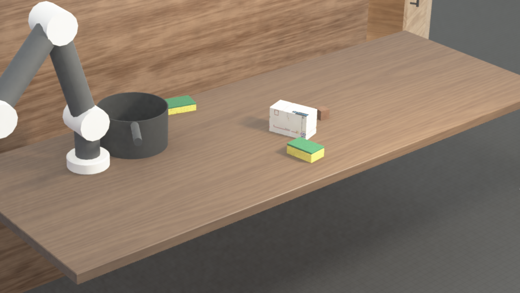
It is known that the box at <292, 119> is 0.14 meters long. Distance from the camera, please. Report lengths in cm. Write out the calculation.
Actual size = 14.0 cm (as stated)
Opposite edges: (269, 114), (315, 126)
Size in pixels = sqrt((315 - 269)^2 + (126 - 114)^2) = 48 px
Focal length: about 1140 px
Depth = focal length * actual size / size in pixels = 1140 * 14.0 / 48 = 332.5 cm
